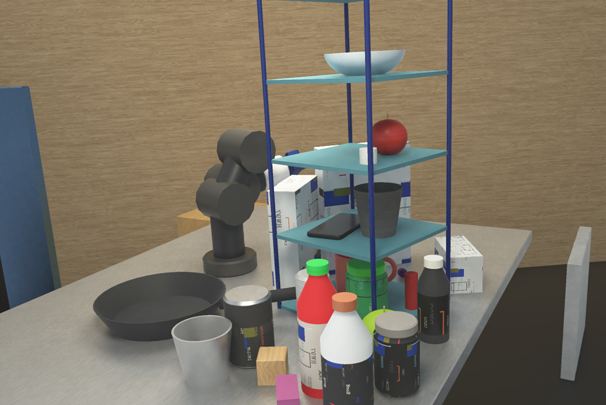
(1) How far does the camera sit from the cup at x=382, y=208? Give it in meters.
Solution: Maybe 0.988 m.
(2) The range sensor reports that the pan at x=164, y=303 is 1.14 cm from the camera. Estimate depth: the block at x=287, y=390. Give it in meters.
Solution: Estimated at 0.768 m.
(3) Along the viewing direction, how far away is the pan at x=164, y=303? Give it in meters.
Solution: 1.14 cm can't be right. It looks like about 1.14 m.
